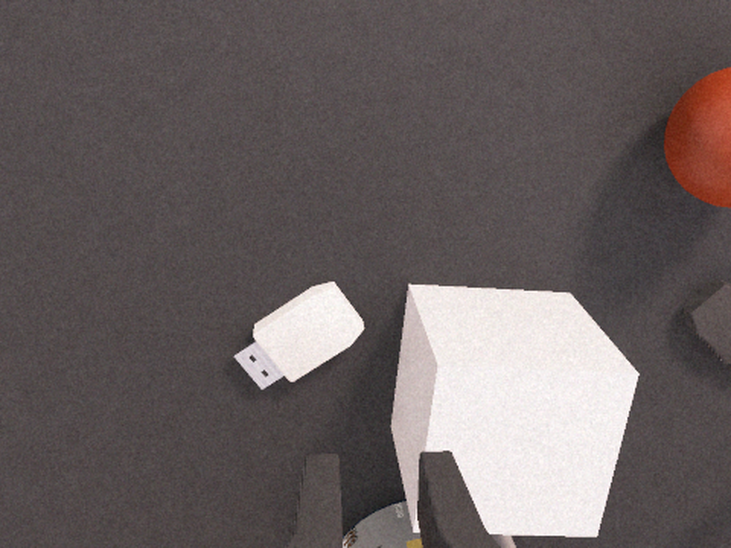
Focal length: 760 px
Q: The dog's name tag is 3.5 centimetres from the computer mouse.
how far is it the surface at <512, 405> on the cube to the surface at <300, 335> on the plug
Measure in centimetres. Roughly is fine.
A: approx. 7 centimetres
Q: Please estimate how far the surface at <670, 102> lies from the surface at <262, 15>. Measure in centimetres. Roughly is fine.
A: approx. 11 centimetres
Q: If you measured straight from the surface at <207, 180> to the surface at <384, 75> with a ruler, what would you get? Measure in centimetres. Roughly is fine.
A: approx. 6 centimetres
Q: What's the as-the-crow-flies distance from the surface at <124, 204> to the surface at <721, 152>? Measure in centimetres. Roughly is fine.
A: approx. 15 centimetres
